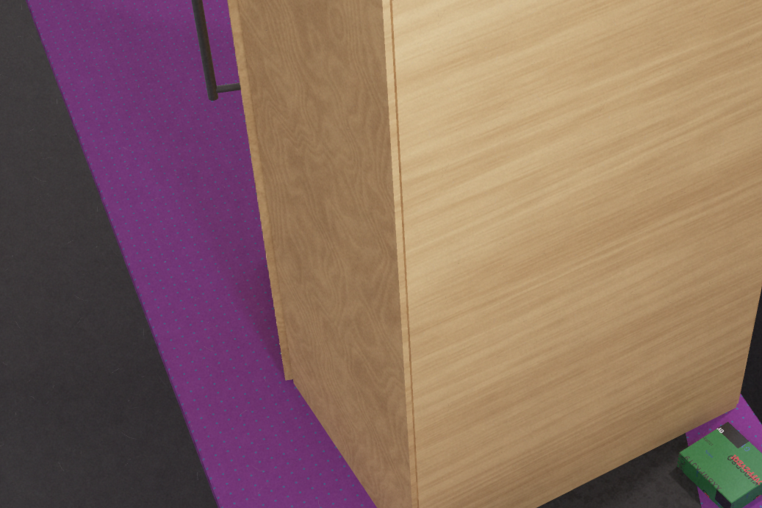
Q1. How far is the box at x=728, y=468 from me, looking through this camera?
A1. 1.64 m

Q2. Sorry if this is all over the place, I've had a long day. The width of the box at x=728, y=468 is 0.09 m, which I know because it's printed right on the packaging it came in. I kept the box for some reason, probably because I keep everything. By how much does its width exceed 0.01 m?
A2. 0.08 m

